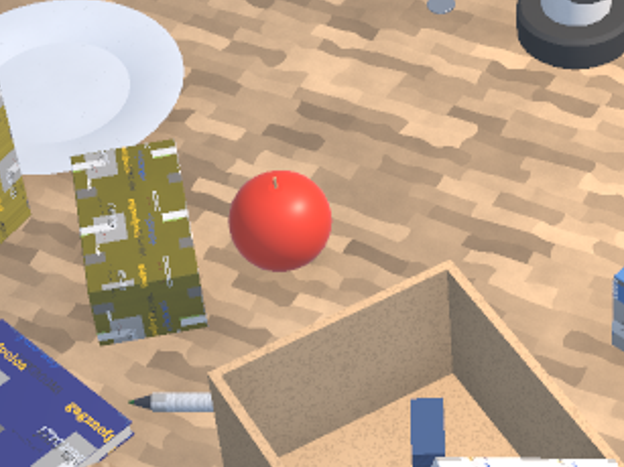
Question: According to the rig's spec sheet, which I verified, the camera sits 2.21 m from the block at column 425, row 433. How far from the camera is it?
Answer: 2.21 m

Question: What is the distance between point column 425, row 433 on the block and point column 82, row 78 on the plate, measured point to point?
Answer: 0.73 m

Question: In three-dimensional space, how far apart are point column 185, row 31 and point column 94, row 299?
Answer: 0.53 m

